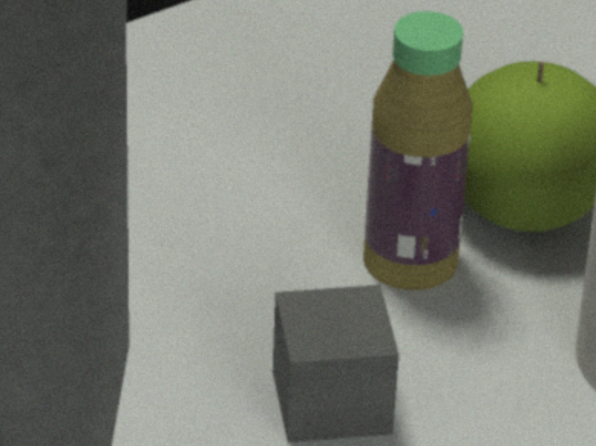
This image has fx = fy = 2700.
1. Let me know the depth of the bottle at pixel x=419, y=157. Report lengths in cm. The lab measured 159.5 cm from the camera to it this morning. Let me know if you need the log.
The camera is 159.5 centimetres from the bottle at pixel x=419, y=157.
